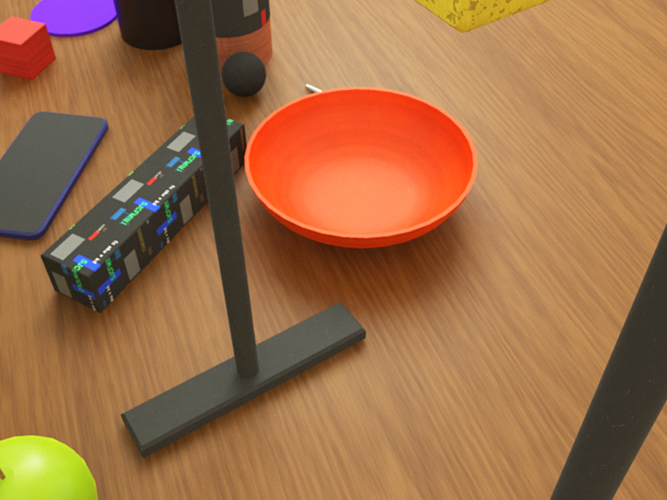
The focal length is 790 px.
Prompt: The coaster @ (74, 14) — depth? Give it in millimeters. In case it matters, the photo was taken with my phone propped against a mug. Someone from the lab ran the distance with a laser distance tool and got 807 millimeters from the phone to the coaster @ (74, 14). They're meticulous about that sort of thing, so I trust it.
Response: The camera is separated from the coaster @ (74, 14) by 807 millimeters.

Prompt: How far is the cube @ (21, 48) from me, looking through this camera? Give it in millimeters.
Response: The range from the camera to the cube @ (21, 48) is 708 millimeters.

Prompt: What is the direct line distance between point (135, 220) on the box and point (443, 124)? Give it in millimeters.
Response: Point (135, 220) on the box and point (443, 124) are 251 millimeters apart.

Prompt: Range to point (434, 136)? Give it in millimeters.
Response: Along the camera's viewing axis, point (434, 136) is 632 millimeters out.

